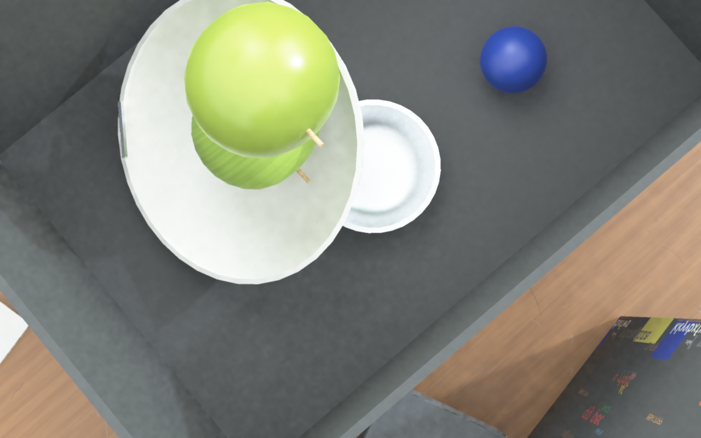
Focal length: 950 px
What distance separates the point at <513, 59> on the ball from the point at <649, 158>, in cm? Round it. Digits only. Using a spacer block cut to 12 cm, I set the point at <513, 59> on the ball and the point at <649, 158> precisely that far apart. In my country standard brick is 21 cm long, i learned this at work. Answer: 12
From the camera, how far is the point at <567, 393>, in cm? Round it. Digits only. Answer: 58
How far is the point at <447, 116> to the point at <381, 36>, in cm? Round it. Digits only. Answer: 7
